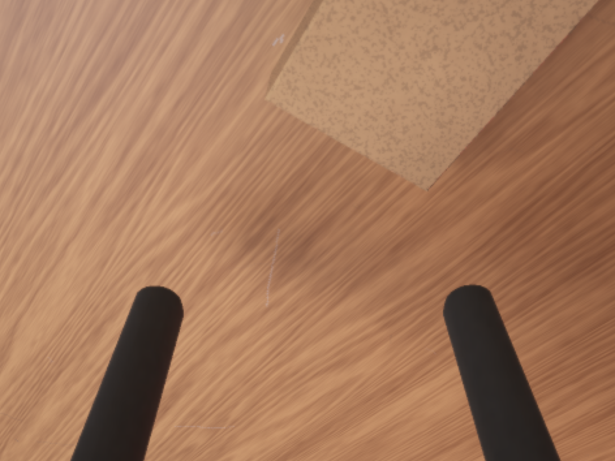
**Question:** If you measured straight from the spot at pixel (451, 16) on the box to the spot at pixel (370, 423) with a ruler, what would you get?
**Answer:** 189 mm

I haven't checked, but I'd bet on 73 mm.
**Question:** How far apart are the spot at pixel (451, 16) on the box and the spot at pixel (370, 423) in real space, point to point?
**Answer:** 189 mm

